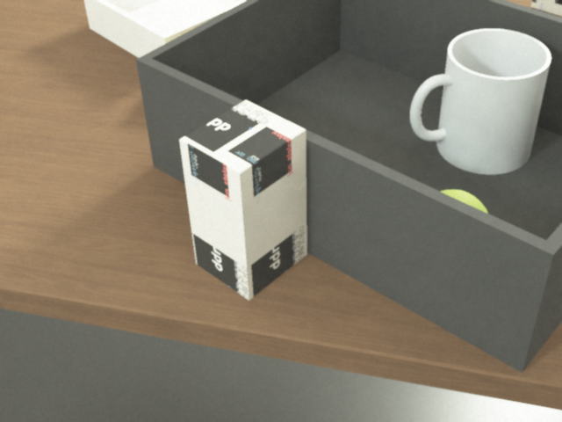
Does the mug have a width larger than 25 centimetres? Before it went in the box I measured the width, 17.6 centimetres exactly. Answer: no
